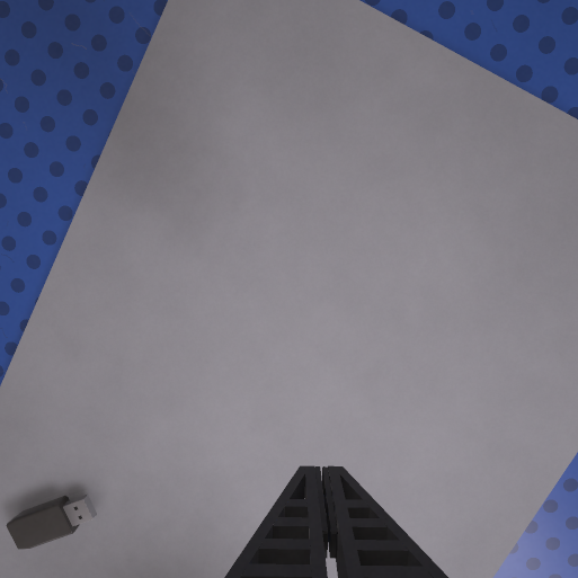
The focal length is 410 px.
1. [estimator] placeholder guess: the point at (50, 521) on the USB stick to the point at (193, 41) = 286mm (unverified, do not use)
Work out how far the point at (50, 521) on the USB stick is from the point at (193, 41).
242mm
